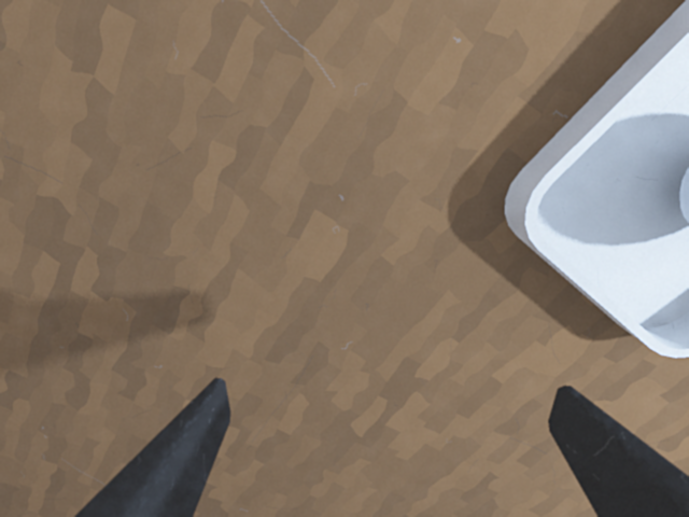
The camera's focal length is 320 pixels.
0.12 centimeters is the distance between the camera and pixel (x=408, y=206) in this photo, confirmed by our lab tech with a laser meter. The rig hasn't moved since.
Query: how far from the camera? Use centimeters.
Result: Roughly 19.2 centimeters. The 0.12 centimeters figure must have the wrong number or unit.
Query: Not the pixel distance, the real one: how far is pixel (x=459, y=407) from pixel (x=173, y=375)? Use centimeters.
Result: Around 21.7 centimeters.
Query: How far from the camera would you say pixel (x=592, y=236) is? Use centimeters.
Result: About 18.9 centimeters.
